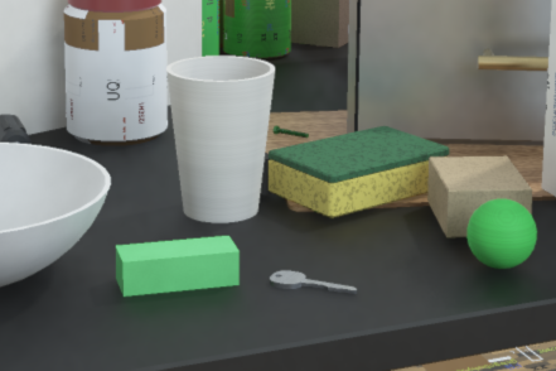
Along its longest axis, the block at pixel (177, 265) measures 71 millimetres.
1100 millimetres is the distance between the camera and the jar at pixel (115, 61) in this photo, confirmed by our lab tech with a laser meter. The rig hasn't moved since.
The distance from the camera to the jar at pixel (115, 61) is 1100 millimetres.
